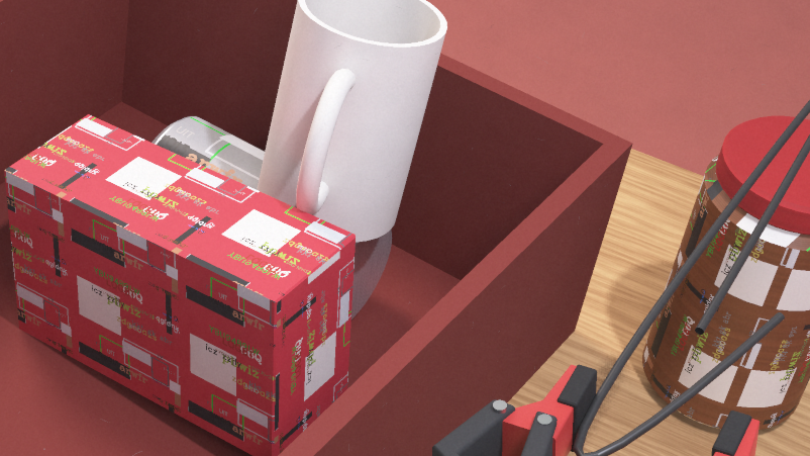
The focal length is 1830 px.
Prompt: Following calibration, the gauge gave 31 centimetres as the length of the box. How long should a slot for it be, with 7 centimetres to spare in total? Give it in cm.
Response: 38 centimetres

